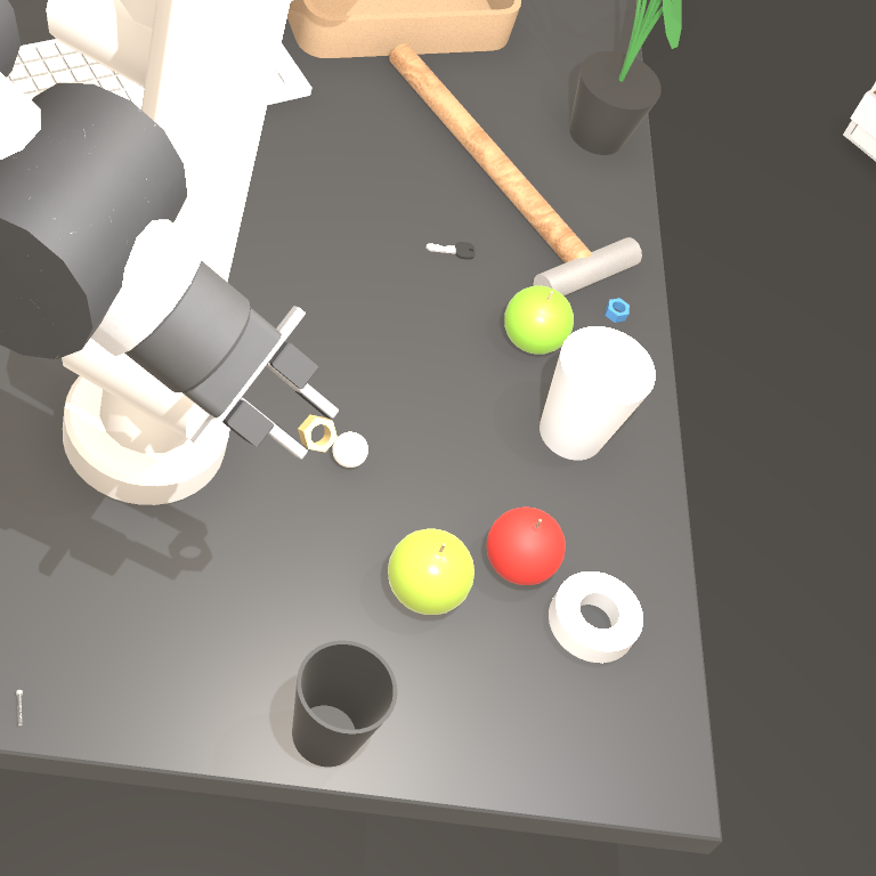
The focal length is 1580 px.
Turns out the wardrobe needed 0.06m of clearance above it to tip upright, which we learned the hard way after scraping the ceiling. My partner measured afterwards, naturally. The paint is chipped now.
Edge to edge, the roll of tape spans 0.07m.
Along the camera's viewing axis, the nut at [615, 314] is 1.439m out.
